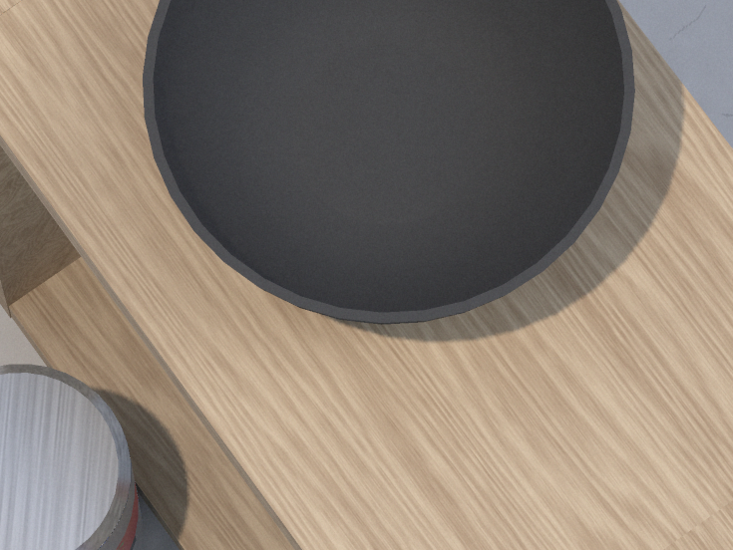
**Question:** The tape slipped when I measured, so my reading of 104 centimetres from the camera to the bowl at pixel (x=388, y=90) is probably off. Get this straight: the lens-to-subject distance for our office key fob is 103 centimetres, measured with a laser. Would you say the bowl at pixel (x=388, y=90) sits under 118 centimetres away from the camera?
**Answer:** Nope.

